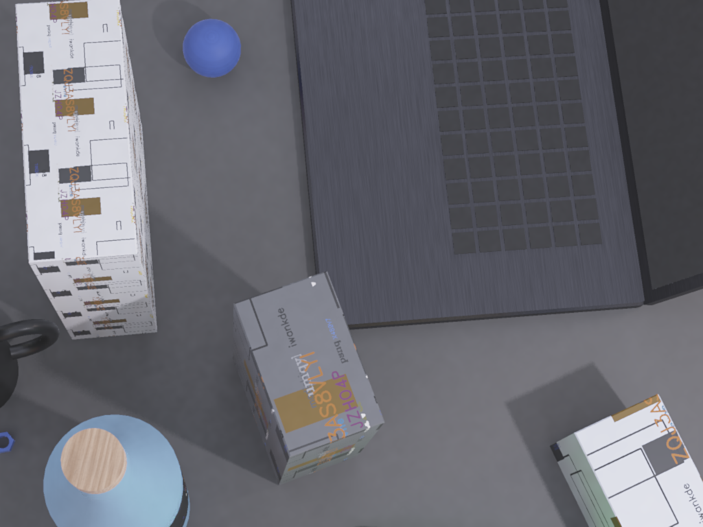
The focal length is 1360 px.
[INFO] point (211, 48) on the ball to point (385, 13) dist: 14.1 cm
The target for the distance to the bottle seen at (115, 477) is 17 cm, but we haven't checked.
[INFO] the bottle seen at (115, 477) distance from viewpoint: 65 cm
